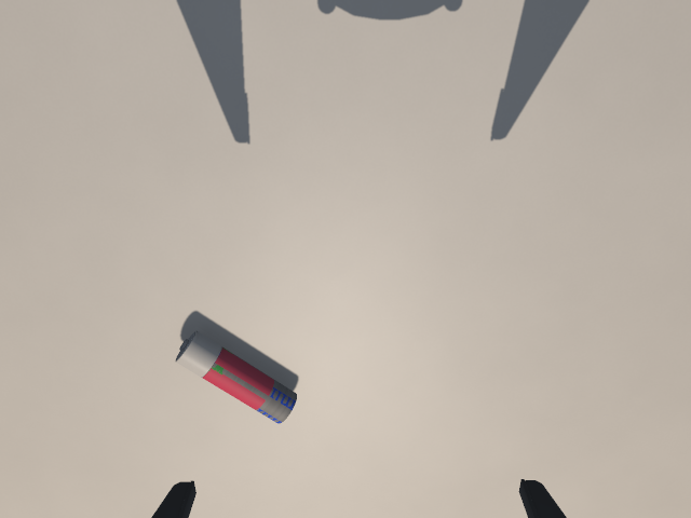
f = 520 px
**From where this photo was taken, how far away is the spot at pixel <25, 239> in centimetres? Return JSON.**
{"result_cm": 19.7}

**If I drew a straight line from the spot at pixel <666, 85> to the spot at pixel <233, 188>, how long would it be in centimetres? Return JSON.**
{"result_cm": 14.9}

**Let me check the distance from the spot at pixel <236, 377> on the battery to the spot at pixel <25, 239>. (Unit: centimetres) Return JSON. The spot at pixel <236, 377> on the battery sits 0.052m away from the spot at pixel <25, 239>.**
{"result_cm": 5.2}

